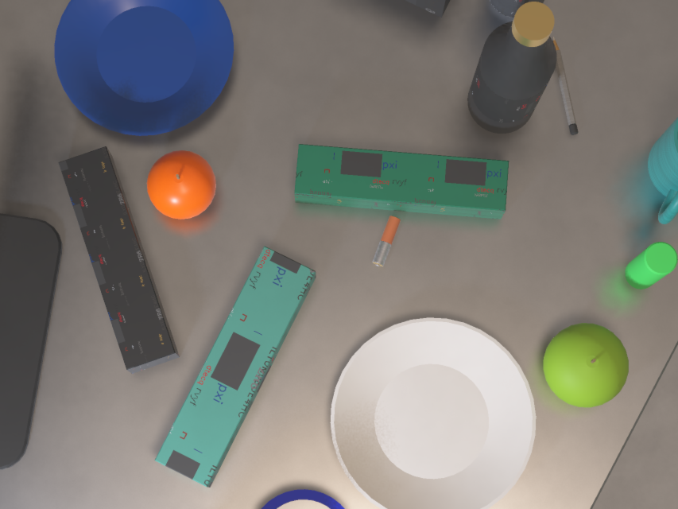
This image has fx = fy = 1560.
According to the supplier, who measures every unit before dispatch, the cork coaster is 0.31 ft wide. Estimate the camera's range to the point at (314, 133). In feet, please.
4.5 ft
